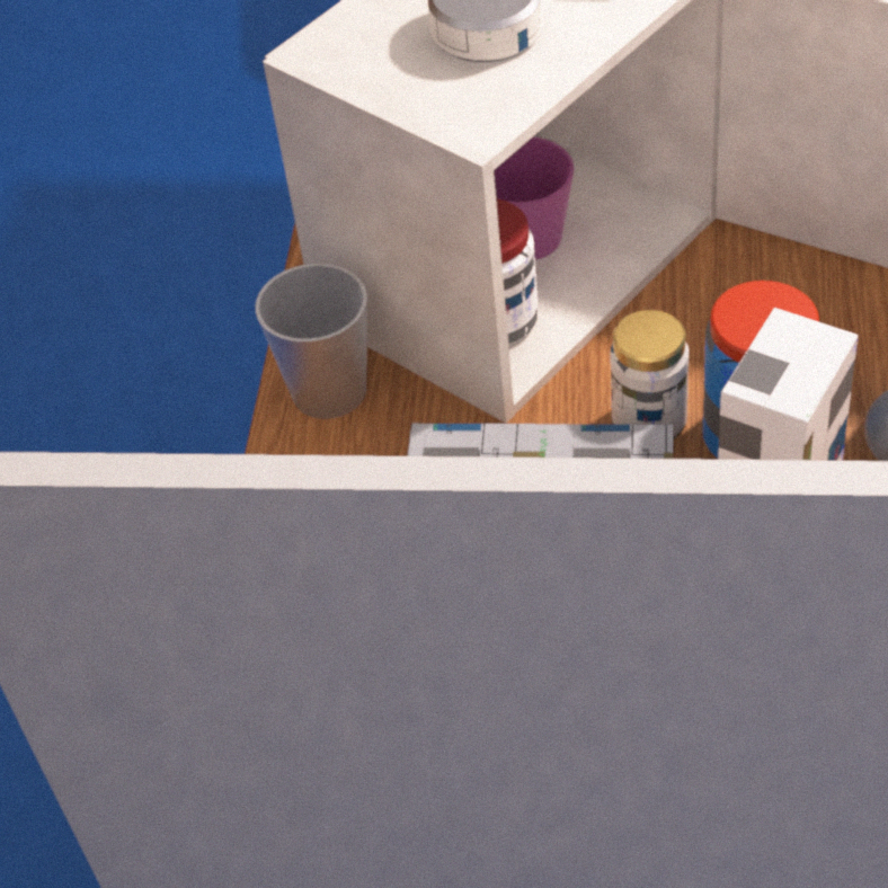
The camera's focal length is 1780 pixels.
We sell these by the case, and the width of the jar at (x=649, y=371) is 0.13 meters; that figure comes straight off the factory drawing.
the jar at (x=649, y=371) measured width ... 0.13 meters
